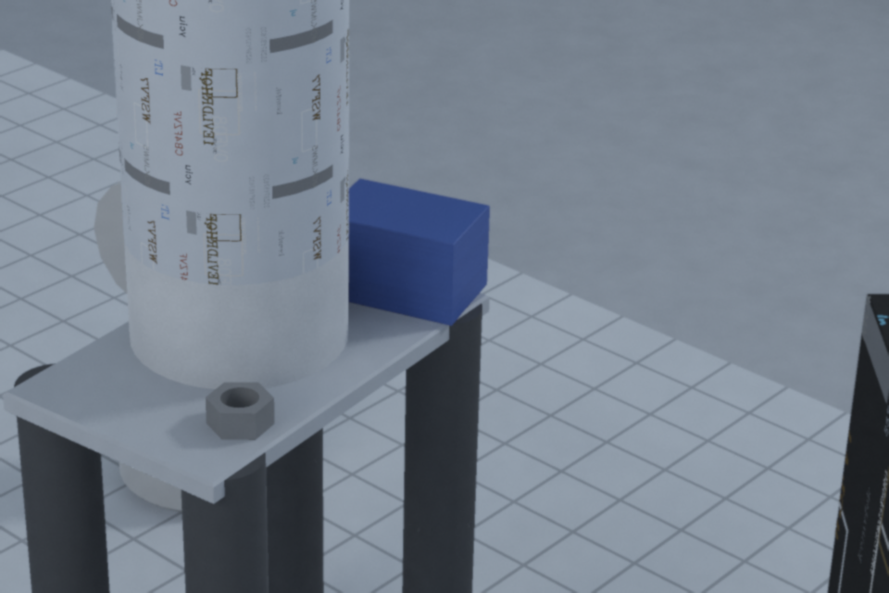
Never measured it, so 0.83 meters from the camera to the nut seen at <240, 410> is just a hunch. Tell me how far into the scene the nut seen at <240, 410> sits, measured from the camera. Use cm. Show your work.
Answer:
Actual size ≈ 2.2 cm
Endpoints: (206, 410), (273, 410)
Size in the image = 273 - 206 = 67 px
Focal length ≈ 2180 px
Distance = focal length · actual size / size in the image = 2180 · 2.2 / 67 = 71.6 cm
